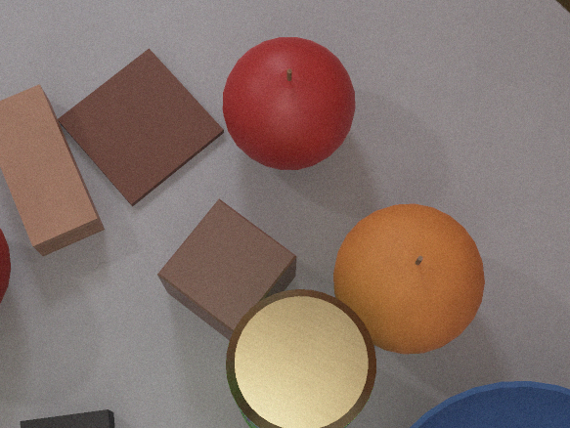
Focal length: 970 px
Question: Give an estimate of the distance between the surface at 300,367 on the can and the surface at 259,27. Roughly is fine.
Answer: 26 cm.

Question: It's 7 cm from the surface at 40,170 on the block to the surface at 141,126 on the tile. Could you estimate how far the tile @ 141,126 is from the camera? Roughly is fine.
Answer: 61 cm.

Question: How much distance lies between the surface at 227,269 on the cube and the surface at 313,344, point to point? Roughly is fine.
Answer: 10 cm.

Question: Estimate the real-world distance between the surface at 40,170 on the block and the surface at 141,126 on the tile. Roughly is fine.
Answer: 7 cm.

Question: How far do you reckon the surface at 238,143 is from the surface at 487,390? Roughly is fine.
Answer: 20 cm.

